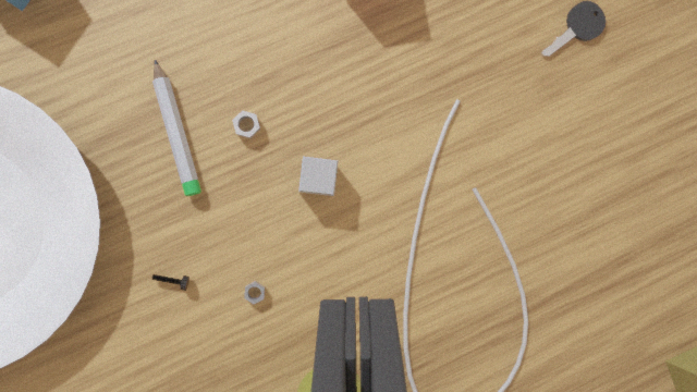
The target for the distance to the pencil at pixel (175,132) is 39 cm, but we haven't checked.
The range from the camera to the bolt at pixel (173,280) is 33 cm.
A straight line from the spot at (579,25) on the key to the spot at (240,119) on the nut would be 25 cm long.
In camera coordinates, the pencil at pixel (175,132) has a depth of 33 cm.
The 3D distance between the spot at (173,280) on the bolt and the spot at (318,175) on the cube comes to 12 cm.
